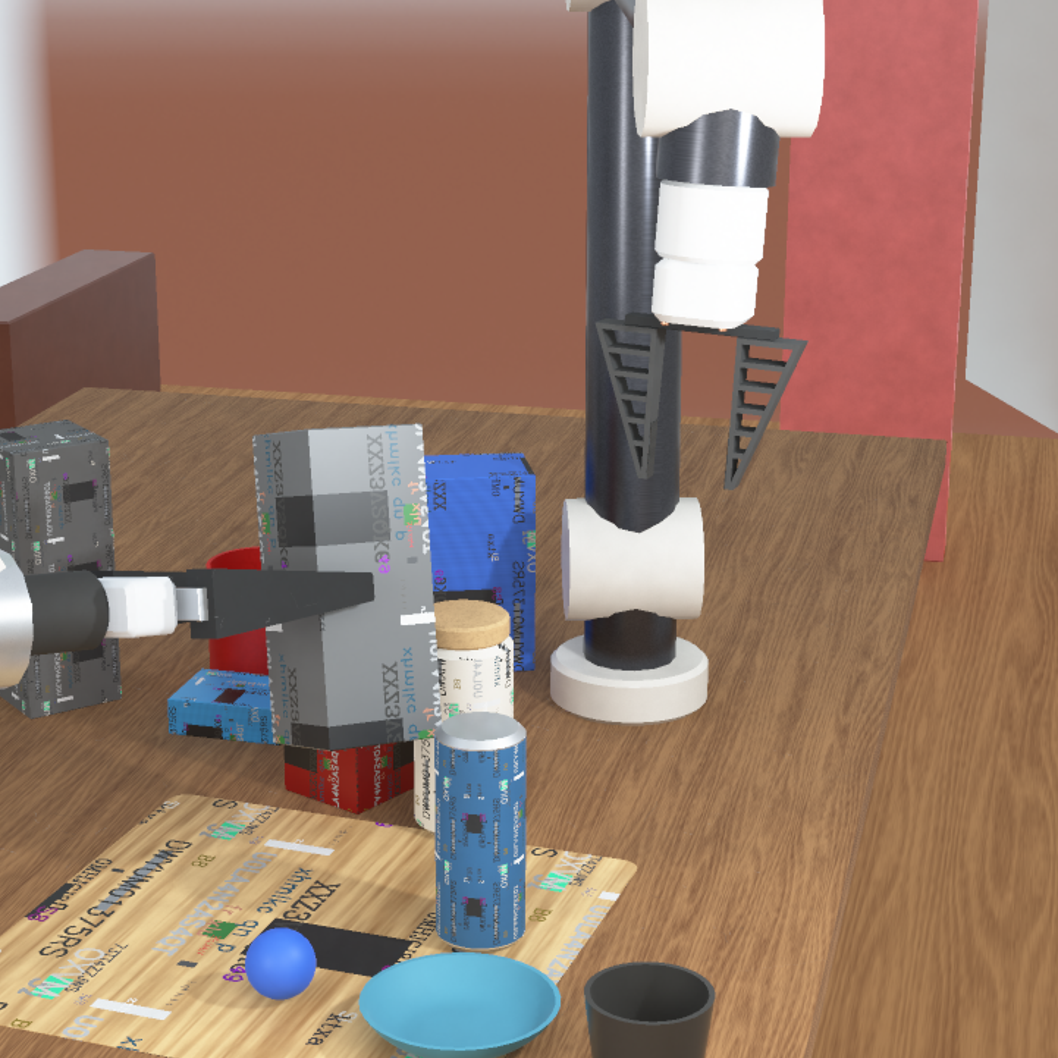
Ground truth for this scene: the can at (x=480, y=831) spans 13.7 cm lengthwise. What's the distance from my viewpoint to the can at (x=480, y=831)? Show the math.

Actual span = 13.7 cm (from the question)
Edges: (480, 712), (480, 953)
Span in the image = 953 − 712 = 241 px
Focal length ≈ 2360 px
Depth = focal length × actual span ÷ span in the image = 2360 × 13.7 ÷ 241 = 134.2 cm
